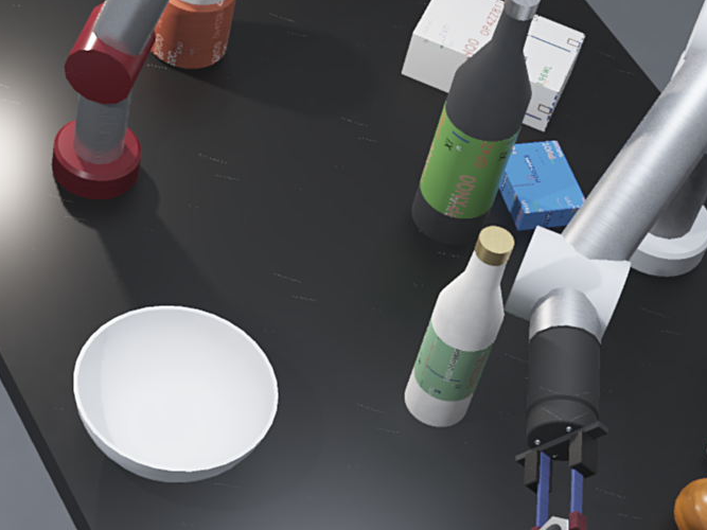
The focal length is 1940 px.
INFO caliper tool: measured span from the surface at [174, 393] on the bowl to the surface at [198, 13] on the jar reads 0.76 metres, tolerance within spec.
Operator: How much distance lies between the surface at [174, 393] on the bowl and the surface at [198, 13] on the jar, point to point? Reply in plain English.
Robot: I get 0.76 metres.
